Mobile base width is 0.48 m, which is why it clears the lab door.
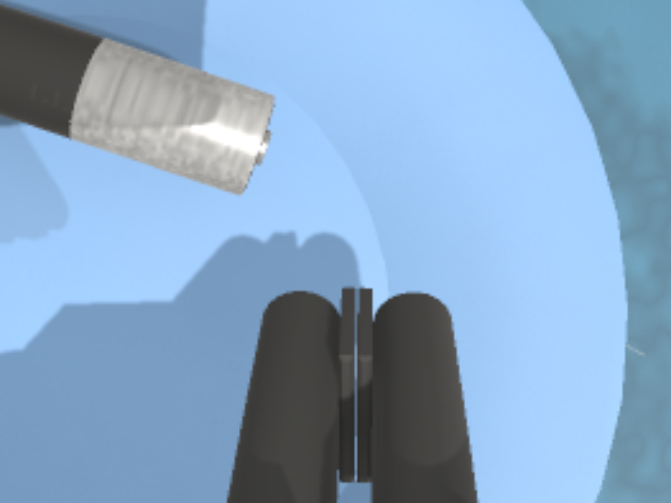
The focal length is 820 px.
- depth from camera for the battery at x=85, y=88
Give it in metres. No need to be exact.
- About 0.13 m
